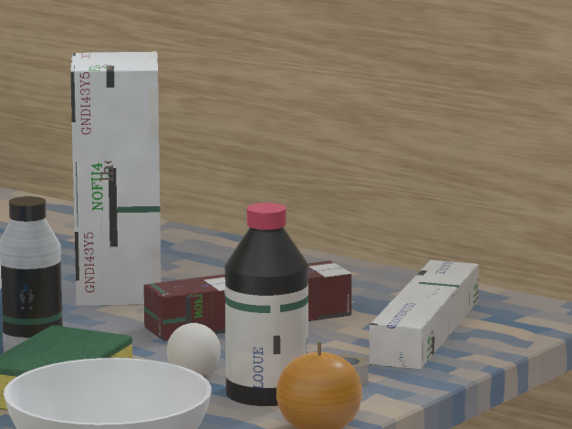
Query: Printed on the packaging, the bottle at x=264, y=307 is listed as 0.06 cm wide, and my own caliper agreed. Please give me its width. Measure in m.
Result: 0.06 cm can't be right. It looks like about 0.06 metres.
